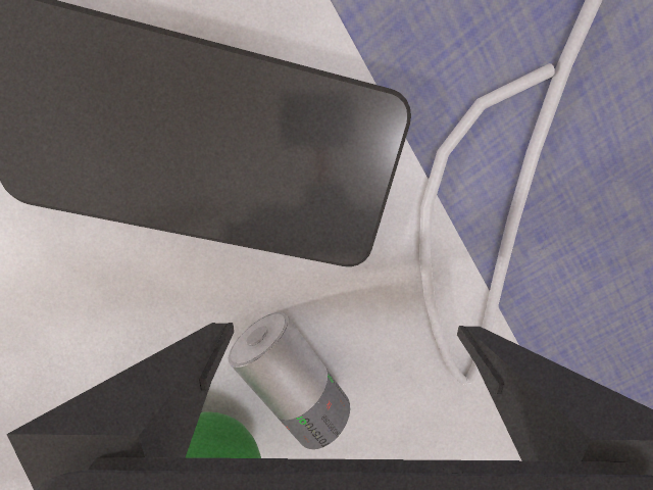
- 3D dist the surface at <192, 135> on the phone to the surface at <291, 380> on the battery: 4.3 inches.
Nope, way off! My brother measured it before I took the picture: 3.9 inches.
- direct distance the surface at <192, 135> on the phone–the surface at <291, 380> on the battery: 3.9 inches.
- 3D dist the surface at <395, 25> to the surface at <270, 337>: 4.8 inches.
